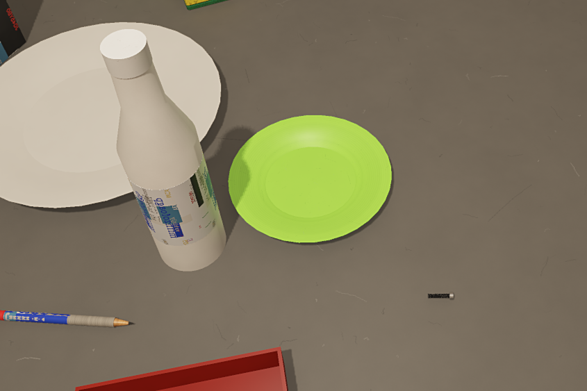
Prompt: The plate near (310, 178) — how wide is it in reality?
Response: Around 152 mm, I'd say.

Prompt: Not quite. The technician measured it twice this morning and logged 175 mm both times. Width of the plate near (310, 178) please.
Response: 175 mm

